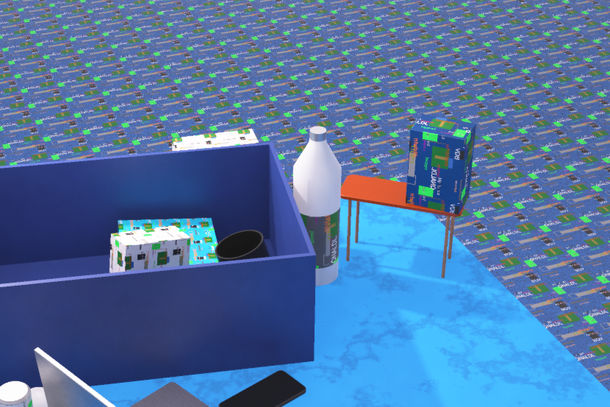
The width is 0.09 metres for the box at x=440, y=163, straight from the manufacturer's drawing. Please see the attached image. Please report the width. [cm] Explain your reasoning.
Physical size = 9.0 cm, as given
There's nothing to calculate: the width is 9.0 cm.
